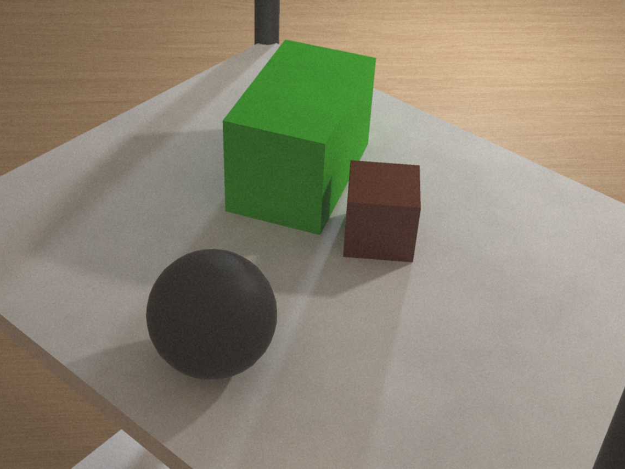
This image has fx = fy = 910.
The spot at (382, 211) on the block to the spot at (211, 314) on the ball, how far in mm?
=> 119 mm.
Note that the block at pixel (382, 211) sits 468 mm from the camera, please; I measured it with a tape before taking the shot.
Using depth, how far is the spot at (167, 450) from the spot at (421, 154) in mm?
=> 258 mm.
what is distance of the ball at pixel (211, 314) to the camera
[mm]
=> 384 mm.
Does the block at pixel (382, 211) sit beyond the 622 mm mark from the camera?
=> No.
